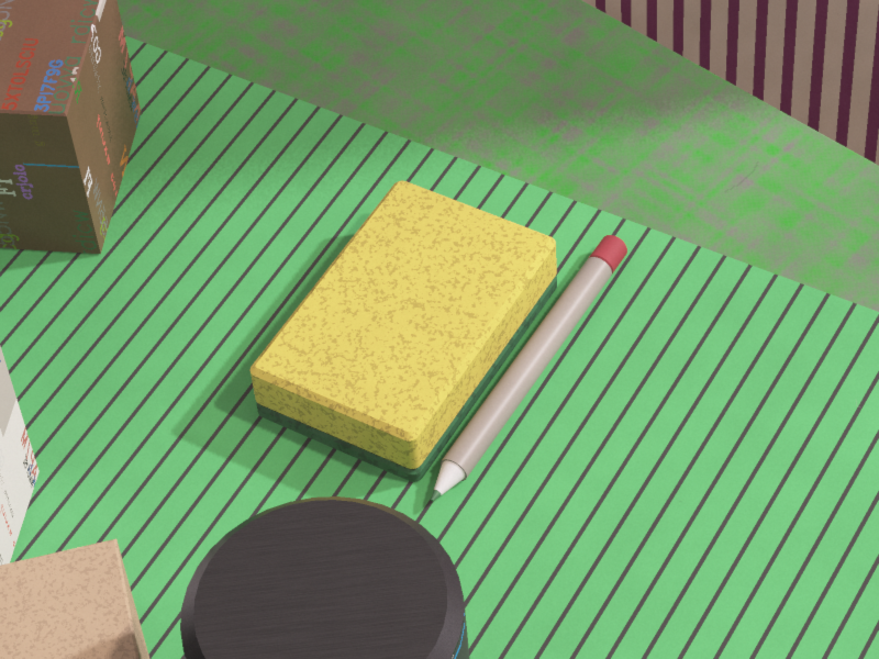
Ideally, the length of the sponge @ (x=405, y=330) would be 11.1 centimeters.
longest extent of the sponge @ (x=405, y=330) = 9.8 centimeters.
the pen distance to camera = 82.8 centimeters.
